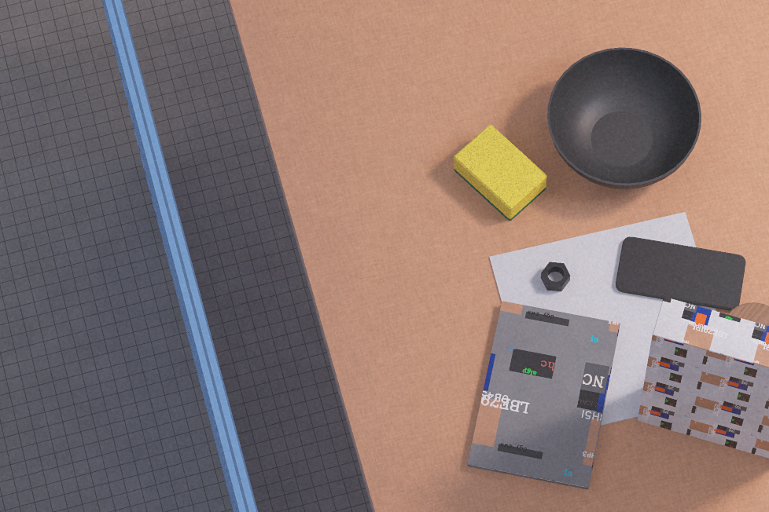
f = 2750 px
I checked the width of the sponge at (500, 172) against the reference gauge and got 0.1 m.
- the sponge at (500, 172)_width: 0.1 m
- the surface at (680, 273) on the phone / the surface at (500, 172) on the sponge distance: 0.35 m
